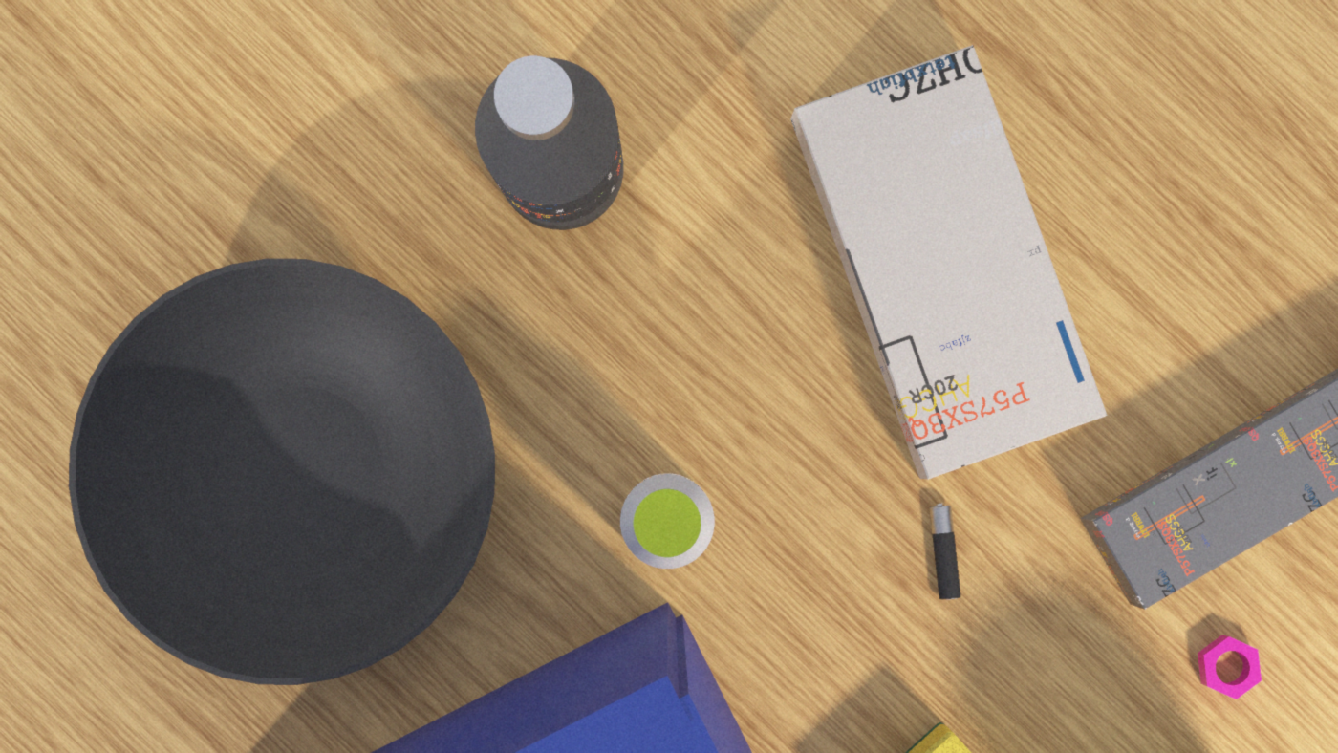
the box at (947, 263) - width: 3.6 inches.
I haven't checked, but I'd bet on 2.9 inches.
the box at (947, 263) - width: 3.6 inches.
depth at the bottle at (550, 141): 36.6 inches.
